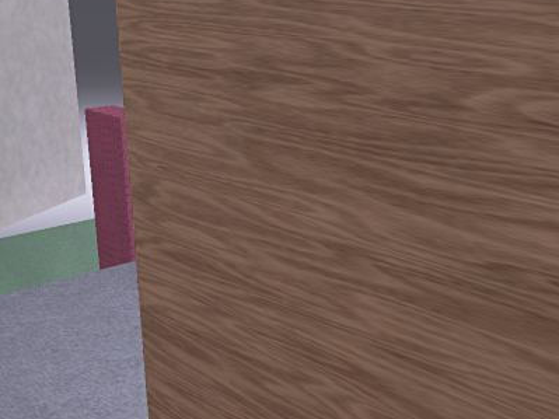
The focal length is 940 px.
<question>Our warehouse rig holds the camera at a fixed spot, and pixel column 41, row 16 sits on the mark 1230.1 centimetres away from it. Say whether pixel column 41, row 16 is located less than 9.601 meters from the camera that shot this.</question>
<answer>no</answer>
